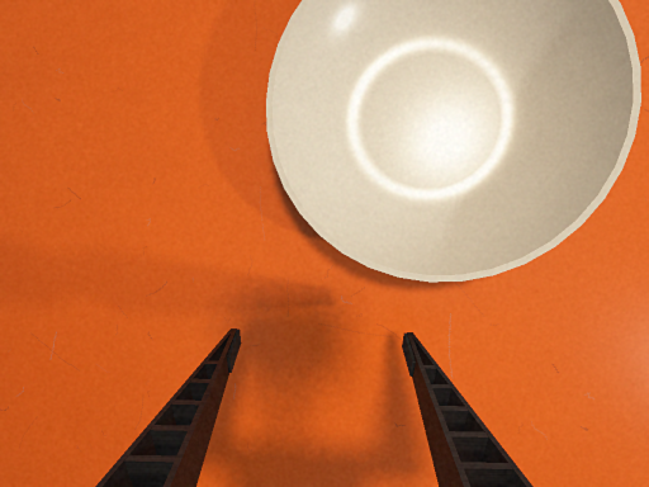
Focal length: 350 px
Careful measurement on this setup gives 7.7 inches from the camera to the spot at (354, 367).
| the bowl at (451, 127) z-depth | 7.1 inches |
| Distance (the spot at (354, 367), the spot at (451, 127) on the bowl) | 5.5 inches |
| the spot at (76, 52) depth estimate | 8.4 inches |
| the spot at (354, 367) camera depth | 7.7 inches |
